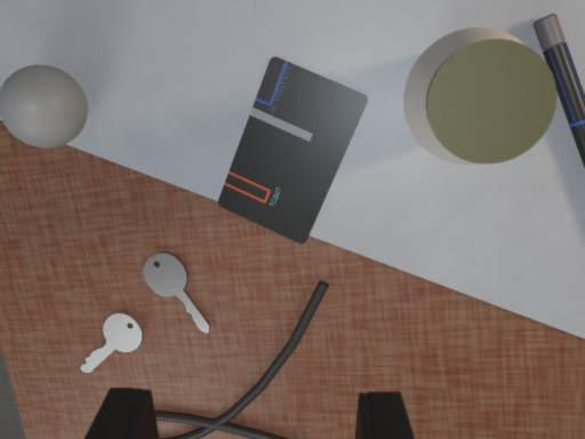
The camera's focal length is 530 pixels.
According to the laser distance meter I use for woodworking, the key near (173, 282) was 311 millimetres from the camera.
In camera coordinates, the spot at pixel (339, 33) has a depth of 259 millimetres.
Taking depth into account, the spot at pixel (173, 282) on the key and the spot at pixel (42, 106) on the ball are 118 millimetres apart.
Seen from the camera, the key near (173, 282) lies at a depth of 311 millimetres.
